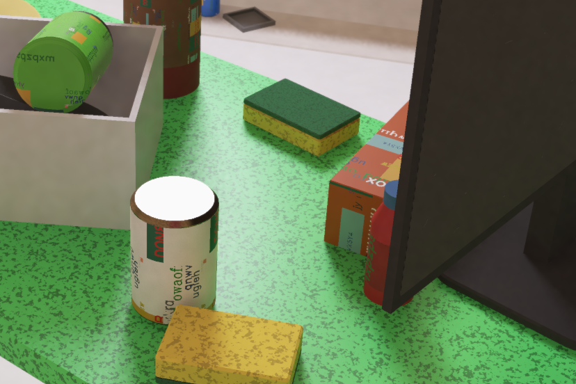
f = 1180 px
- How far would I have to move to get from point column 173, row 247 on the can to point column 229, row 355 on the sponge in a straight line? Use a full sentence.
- The 3D distance between point column 173, row 247 on the can and point column 229, row 355 on the sponge comes to 98 mm.
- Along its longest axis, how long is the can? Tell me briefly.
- The longest visible dimension of the can is 113 mm.
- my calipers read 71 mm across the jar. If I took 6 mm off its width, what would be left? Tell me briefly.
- That would be 65 mm.
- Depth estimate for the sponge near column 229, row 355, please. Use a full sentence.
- The camera is separated from the sponge near column 229, row 355 by 944 mm.
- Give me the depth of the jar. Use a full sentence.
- Seen from the camera, the jar lies at a depth of 1086 mm.
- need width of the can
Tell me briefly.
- The can measures 72 mm across.
